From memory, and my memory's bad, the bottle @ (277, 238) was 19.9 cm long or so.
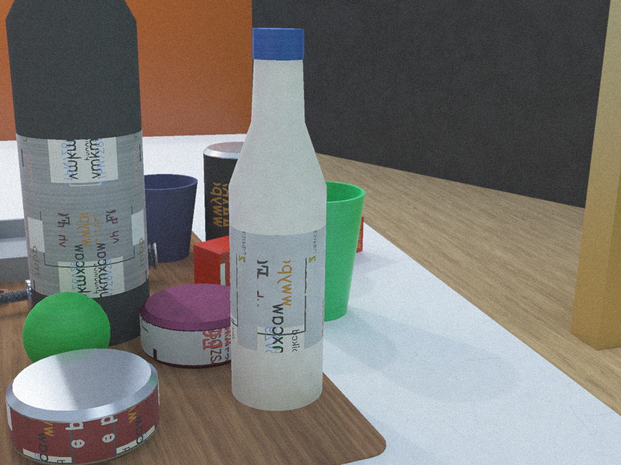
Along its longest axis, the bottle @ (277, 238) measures 23.1 cm.
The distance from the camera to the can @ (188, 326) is 51.3 cm.
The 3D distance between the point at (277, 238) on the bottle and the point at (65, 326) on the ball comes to 15.6 cm.
